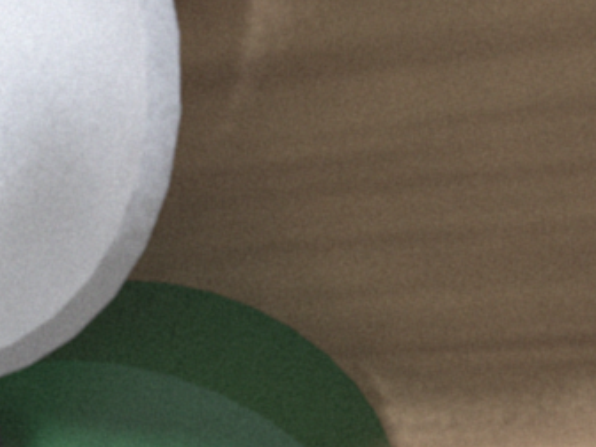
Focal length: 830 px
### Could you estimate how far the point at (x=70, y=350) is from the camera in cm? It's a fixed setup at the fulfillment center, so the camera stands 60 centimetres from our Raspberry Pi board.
10 centimetres

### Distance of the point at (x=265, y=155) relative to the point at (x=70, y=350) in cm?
3.3 centimetres

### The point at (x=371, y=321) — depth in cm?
11.1 centimetres

